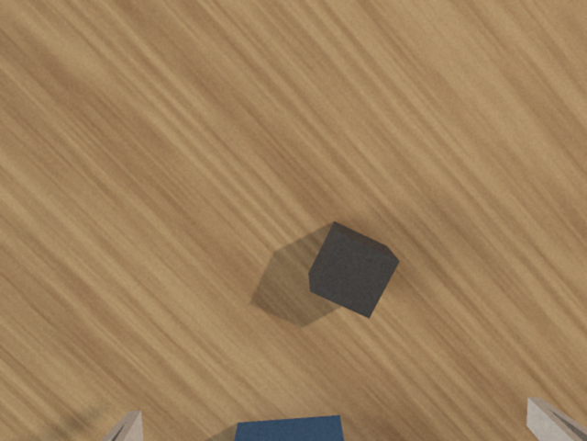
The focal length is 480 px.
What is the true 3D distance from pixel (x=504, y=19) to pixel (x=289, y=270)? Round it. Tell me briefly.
Going straight from pixel (x=504, y=19) to pixel (x=289, y=270) covers 6 inches.
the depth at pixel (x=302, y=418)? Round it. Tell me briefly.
In camera coordinates, pixel (x=302, y=418) has a depth of 10 inches.
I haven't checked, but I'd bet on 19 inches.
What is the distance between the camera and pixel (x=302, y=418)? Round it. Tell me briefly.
The range from the camera to pixel (x=302, y=418) is 10 inches.
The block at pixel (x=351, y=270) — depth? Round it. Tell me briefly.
The camera sees the block at pixel (x=351, y=270) at a depth of 8 inches.
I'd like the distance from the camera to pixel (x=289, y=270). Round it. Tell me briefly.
The z-distance from the camera to pixel (x=289, y=270) is 10 inches.
